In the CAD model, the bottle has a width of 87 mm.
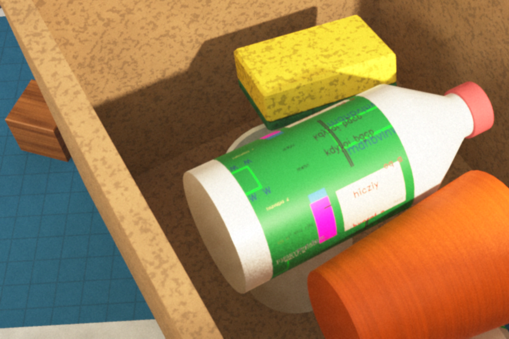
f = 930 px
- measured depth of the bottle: 608 mm
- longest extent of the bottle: 231 mm
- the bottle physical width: 87 mm
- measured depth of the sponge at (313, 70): 739 mm
